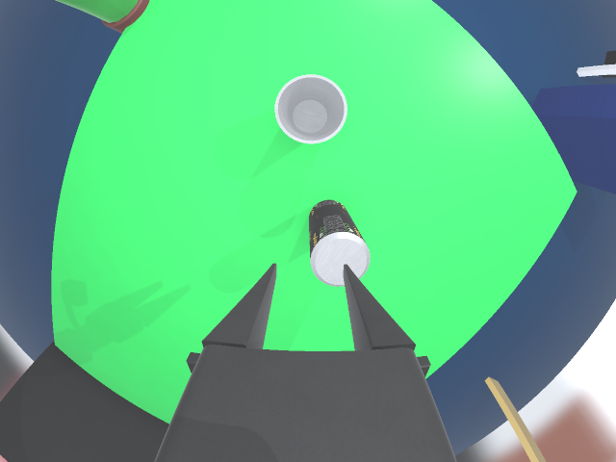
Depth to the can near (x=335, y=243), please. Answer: ~21.6 cm
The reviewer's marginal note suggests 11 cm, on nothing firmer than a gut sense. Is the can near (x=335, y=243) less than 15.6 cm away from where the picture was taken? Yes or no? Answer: no
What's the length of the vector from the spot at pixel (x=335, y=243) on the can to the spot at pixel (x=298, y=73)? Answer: ~22.1 cm
